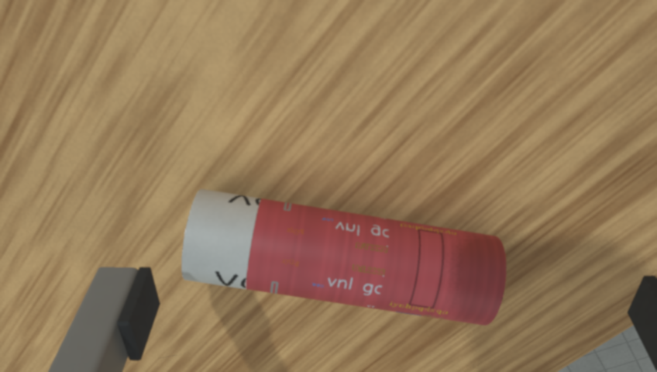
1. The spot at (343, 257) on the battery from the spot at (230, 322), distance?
roughly 0.06 m
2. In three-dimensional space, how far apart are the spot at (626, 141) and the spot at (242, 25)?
roughly 0.08 m
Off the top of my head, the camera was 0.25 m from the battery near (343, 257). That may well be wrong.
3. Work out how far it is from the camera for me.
roughly 0.12 m
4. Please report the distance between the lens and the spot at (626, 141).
roughly 0.12 m
